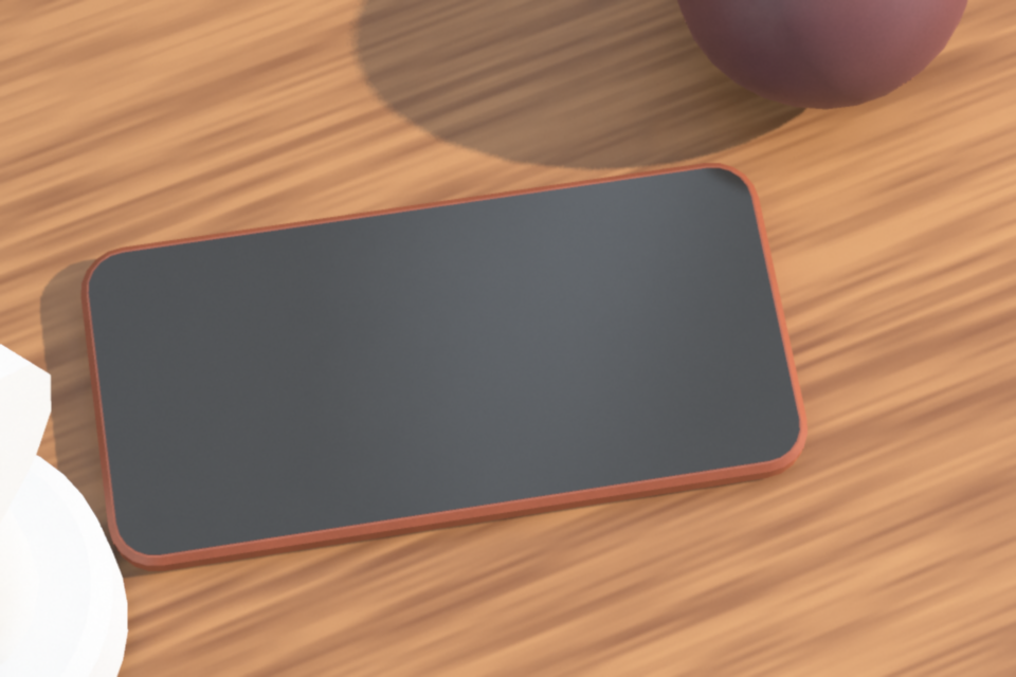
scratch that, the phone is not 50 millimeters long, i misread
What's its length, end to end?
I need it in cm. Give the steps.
Distance from the camera ~ 58.9 cm
Endpoints: (95, 416), (782, 310)
Size in pixels = sqrt((782 - 95)**2 + (416 - 310)**2) = 695 px
Focal length ~ 2570 px
Actual size = distance from the camera * size in pixels / focal length = 58.9 * 695 / 2570 = 15.9 cm
